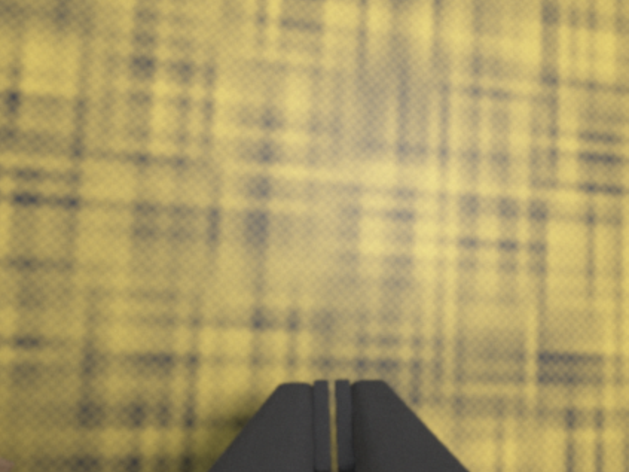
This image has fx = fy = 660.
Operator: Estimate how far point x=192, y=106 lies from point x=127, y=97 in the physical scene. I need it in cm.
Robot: roughly 1.2cm
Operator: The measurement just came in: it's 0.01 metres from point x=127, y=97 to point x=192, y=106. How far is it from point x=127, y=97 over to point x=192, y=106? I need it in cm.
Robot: 1cm
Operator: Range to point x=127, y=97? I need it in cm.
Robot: roughly 10.4cm
